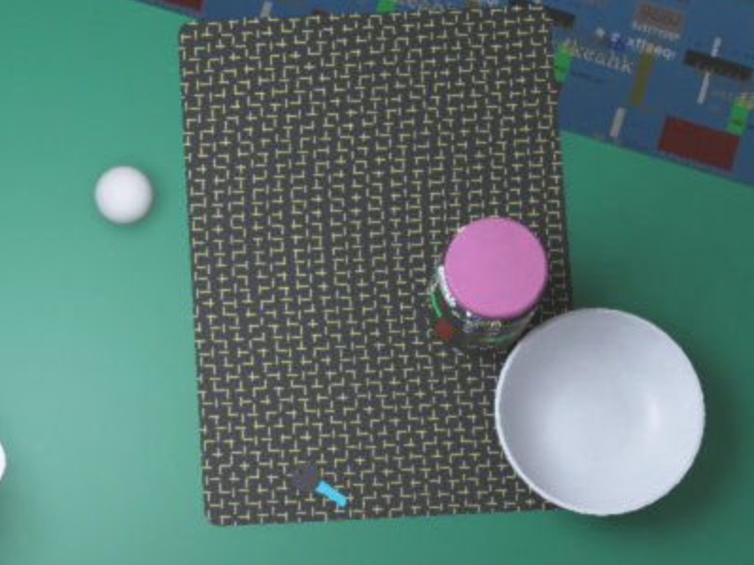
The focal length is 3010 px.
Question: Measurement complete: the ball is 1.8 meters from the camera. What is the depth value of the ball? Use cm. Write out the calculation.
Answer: Distance from the camera = 180.0 cm, as given
Answer: 180.0 cm
